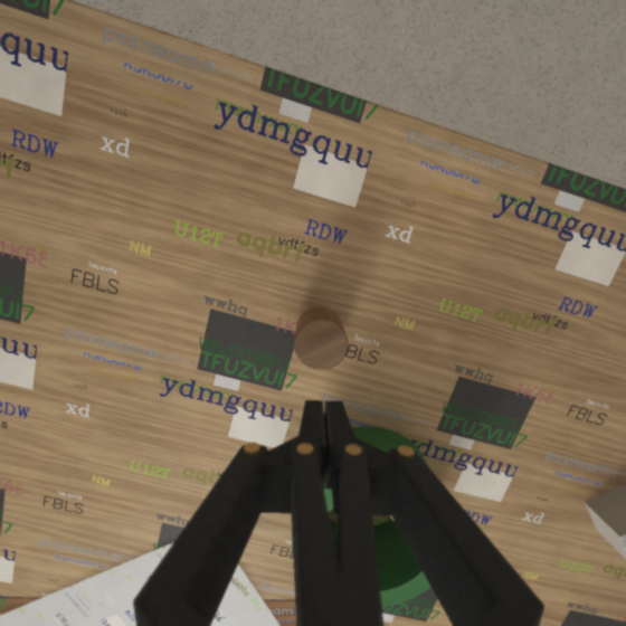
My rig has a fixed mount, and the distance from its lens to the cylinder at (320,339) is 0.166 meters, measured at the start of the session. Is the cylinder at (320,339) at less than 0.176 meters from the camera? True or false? true
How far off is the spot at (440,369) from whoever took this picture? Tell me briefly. Relative to the camera, the spot at (440,369) sits at a depth of 0.202 meters.
